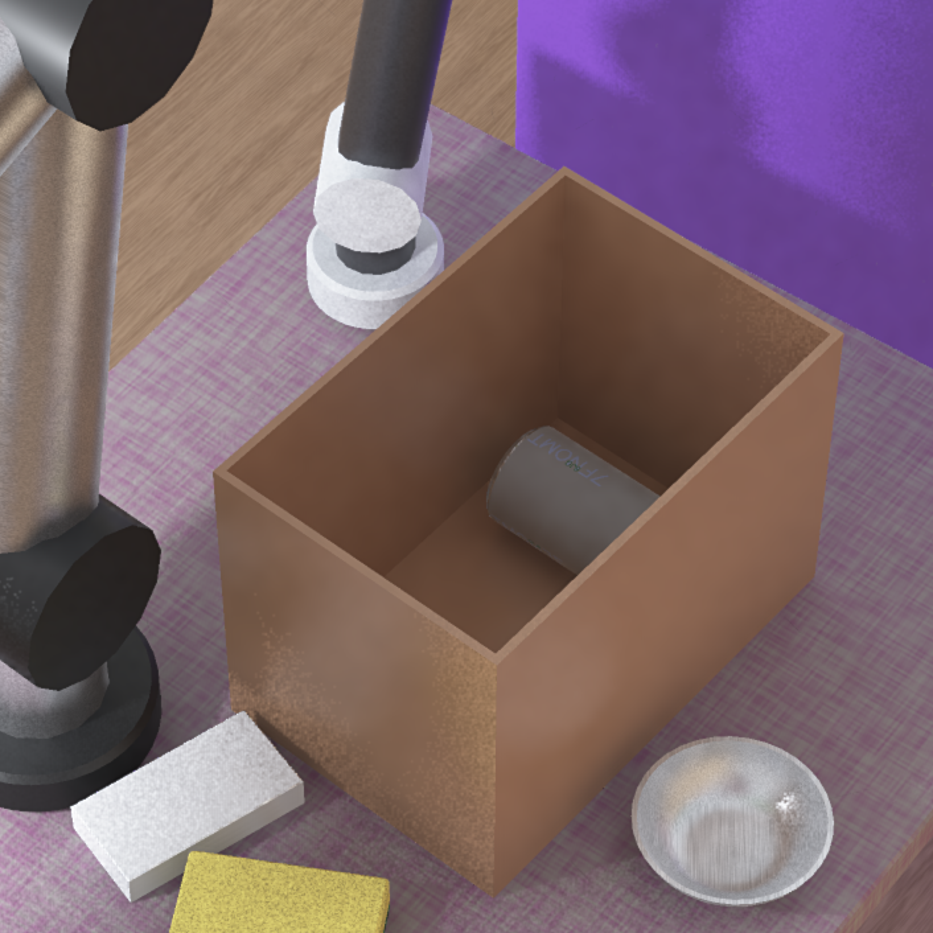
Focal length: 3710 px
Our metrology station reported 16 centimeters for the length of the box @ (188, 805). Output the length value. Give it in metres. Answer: 0.16 m
